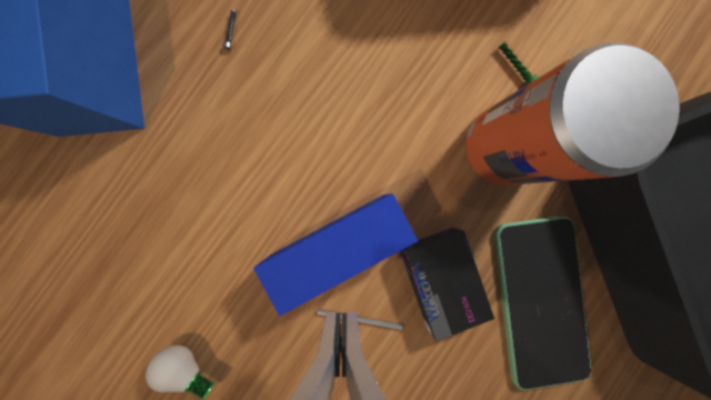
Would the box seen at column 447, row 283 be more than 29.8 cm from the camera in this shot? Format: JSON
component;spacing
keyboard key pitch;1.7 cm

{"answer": false}

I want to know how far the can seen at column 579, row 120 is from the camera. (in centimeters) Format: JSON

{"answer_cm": 14.6}

